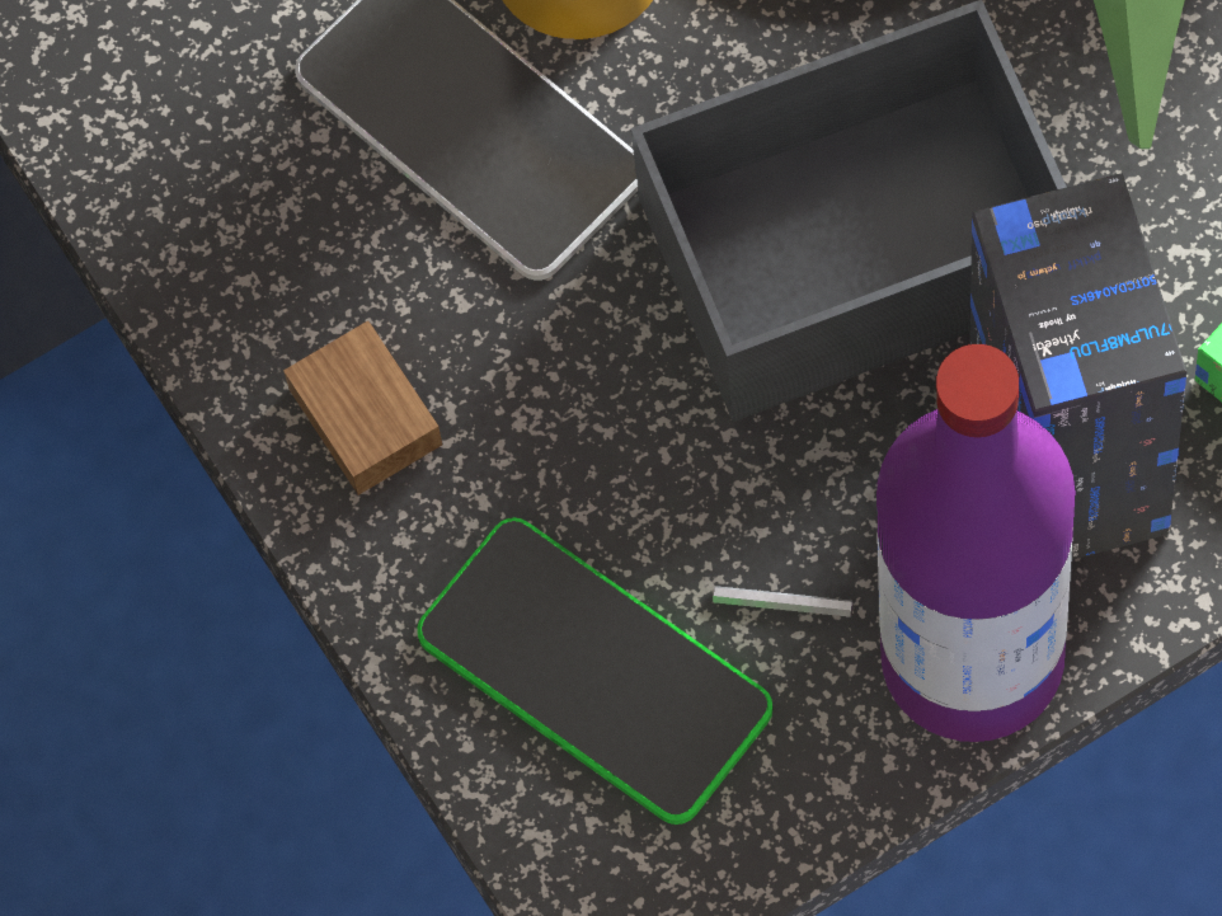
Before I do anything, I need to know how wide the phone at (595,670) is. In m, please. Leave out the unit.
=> 0.07
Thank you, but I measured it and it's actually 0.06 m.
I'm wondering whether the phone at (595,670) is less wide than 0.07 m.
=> Yes
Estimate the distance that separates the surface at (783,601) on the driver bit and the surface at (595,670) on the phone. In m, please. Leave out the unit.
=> 0.07
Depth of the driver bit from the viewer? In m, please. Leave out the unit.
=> 2.09
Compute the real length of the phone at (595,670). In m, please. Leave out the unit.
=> 0.13
